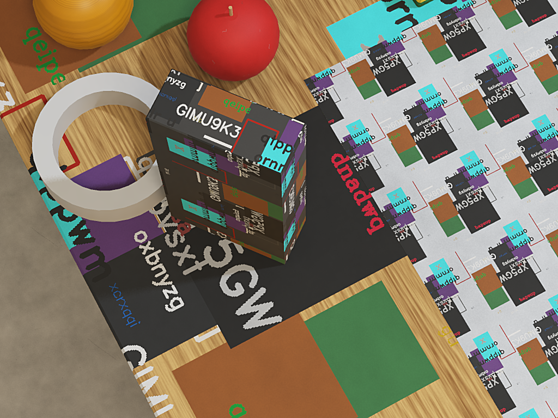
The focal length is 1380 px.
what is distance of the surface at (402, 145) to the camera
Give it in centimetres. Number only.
98.5
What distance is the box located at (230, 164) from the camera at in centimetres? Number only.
81.8
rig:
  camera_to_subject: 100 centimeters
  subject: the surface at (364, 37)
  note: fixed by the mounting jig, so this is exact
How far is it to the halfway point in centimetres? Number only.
50
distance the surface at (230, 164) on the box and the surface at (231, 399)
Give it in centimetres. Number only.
18.5
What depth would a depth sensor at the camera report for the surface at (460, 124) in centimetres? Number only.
97.5
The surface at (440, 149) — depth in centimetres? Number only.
96.9
